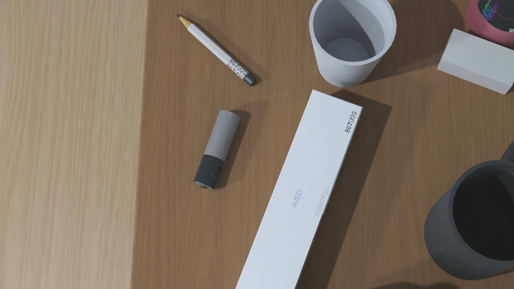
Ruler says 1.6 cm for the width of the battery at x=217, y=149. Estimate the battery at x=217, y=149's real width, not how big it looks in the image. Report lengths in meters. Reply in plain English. Width-wise, the battery at x=217, y=149 comes in at 0.016 m.
